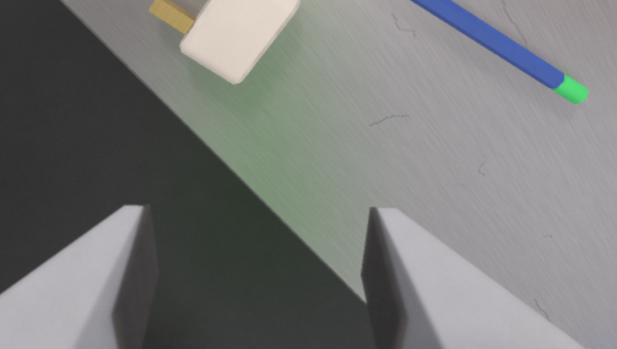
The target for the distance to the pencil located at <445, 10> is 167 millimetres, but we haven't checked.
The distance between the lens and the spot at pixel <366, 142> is 231 millimetres.
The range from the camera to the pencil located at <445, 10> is 190 millimetres.
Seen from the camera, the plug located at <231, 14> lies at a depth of 179 millimetres.
